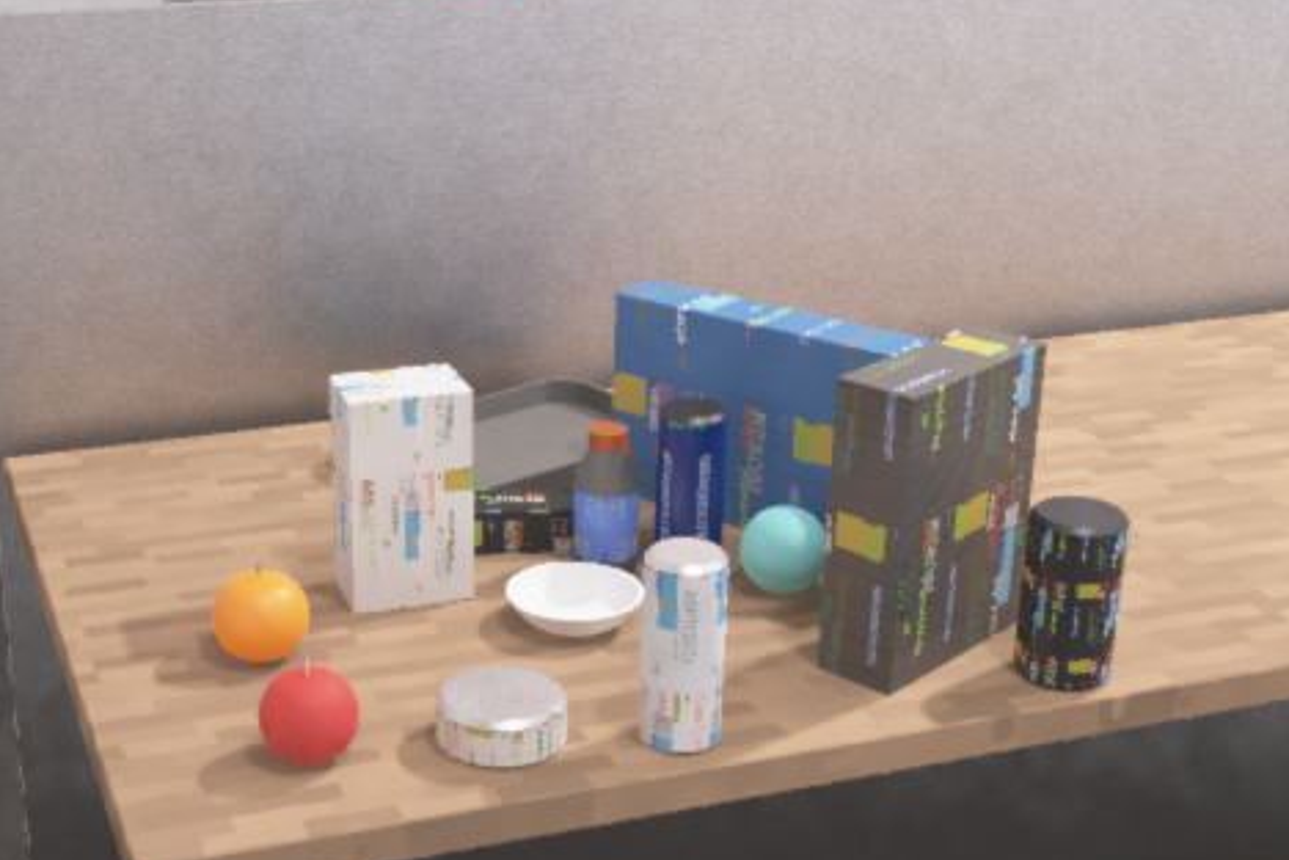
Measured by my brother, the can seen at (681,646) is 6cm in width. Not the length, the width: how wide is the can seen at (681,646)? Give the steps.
True size = 6.0 cm (given)
So the width is 6.0 cm.
